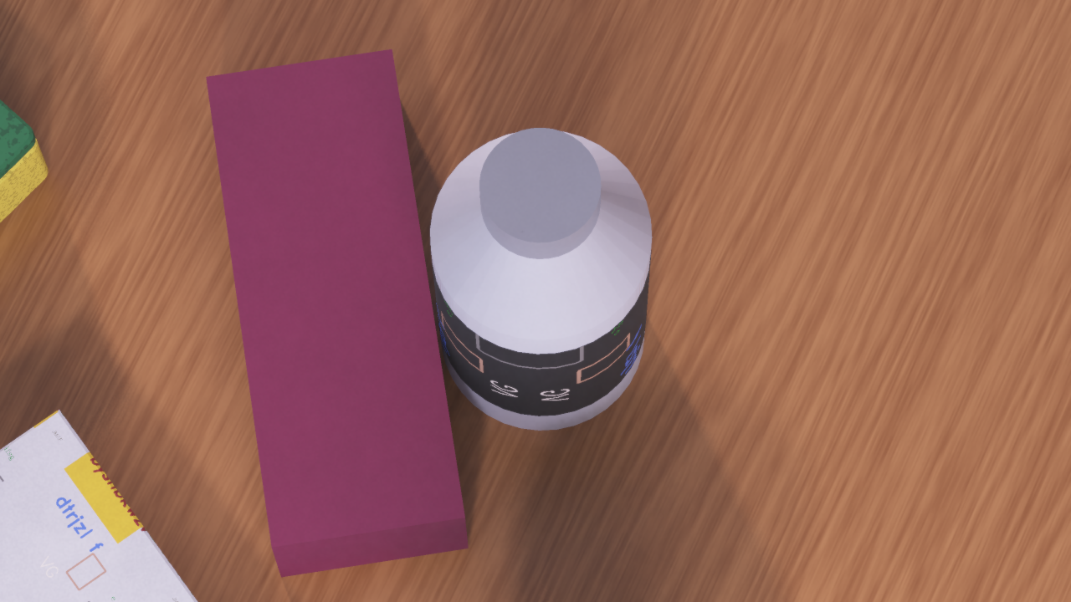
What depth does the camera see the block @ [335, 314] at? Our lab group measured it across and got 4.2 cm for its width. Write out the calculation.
Physical span ≈ 4.2 cm (given)
Edges: (241, 327), (430, 299)
Span in the image = √((430 − 241)² + (327 − 299)²) = 191 px
Focal length ≈ 3690 px
Distance = focal length × physical span ÷ span in the image = 3690 × 4.2 ÷ 191 = 81.1 cm
